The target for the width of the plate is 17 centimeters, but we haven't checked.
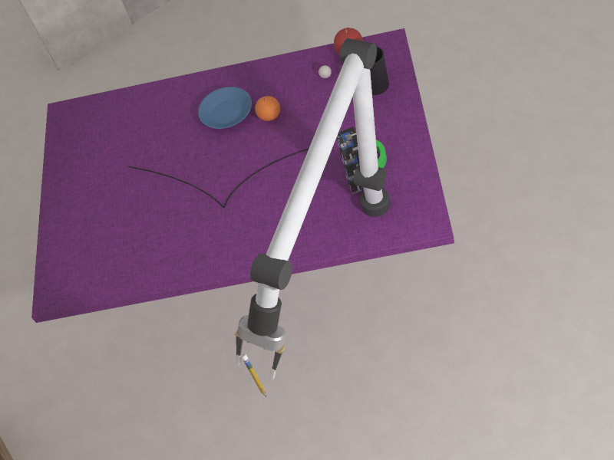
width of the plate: 14 centimeters
